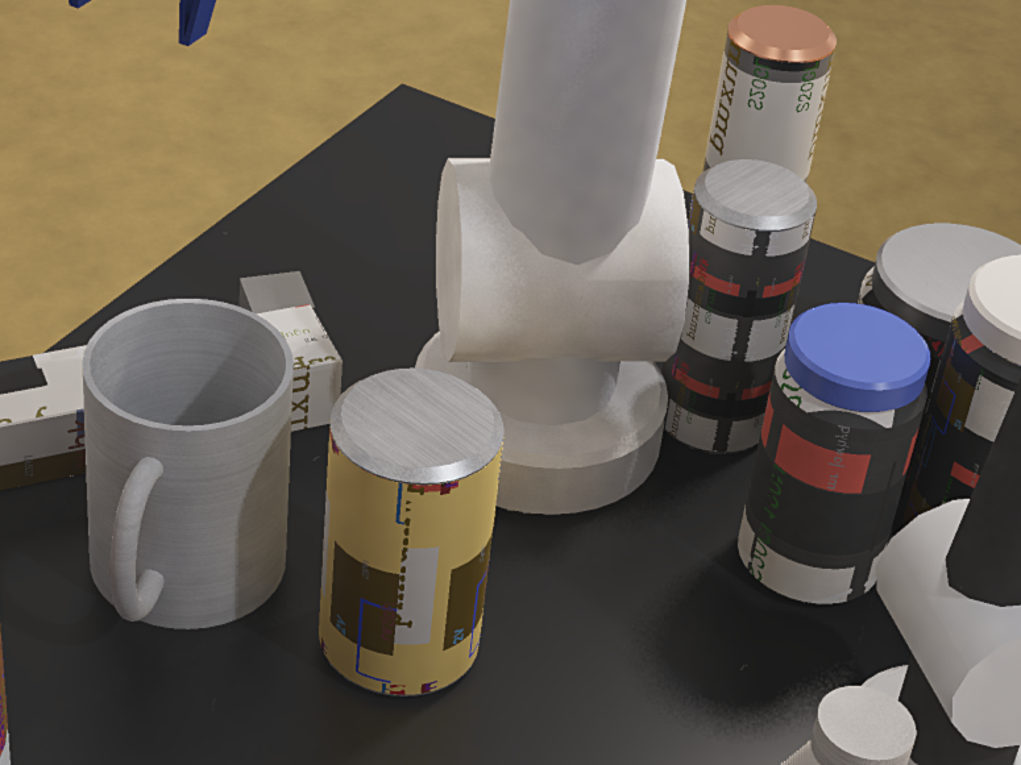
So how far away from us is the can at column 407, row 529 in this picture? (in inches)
Depth: 29.9 inches.
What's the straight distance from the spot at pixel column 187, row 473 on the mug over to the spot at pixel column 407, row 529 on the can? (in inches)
They're about 3.6 inches apart.
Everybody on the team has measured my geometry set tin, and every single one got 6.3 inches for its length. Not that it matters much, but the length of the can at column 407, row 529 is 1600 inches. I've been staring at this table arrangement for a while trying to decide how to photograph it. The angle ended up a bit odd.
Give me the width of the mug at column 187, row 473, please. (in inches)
Just about 3.2 inches.
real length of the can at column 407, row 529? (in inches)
It looks closer to 5.2 inches, so I'd double-check that 1600 inches.
